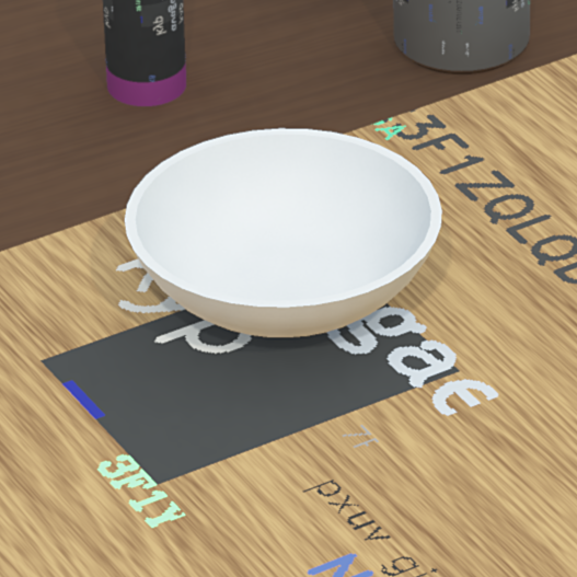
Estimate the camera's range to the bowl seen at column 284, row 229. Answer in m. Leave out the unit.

1.27

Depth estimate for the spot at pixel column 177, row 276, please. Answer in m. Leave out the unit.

1.24

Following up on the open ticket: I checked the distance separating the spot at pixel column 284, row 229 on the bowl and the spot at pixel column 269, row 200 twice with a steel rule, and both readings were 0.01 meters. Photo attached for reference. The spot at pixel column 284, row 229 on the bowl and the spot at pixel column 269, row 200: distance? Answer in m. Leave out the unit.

0.01

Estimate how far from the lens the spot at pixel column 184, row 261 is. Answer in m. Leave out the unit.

1.28

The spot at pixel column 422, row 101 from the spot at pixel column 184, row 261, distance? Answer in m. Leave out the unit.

1.1

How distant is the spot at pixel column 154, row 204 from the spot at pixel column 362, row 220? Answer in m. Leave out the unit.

0.06

